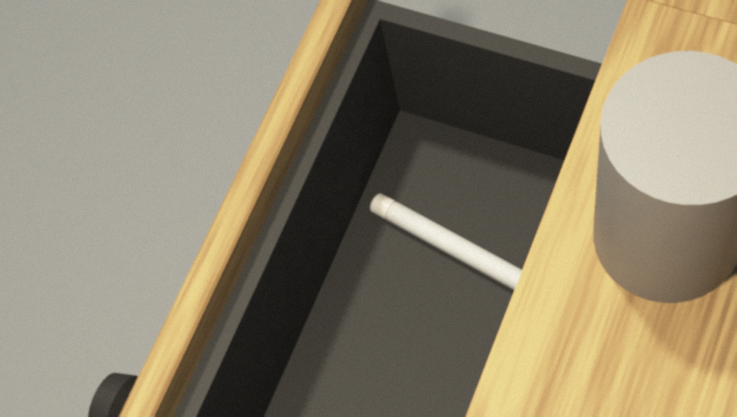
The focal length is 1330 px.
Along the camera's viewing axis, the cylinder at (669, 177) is 14.6 inches out.
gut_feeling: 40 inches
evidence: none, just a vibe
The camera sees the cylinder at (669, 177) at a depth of 14.6 inches.
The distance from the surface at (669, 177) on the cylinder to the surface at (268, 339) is 8.4 inches.
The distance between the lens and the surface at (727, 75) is 15.1 inches.
